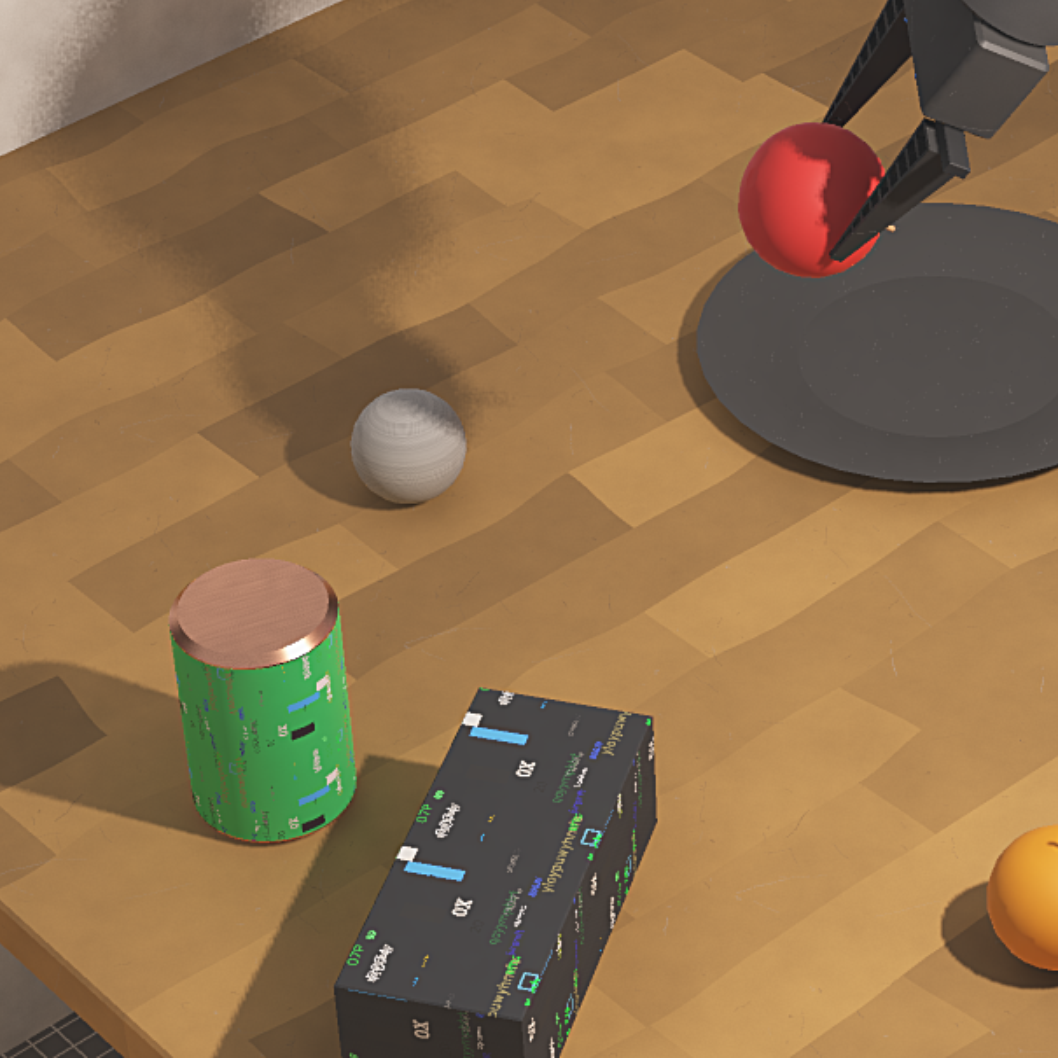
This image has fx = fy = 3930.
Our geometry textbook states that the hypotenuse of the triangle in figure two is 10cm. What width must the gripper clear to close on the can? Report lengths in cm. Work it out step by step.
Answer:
Depth: about 171.9 cm
Opposite edges: (181, 711), (346, 690)
Size in the image = sqrt((346 - 181)^2 + (711 - 690)^2) = 166 px
Real size = depth * size in the image / focal length = 171.9 * 166 / 3930 = 7.3 cm
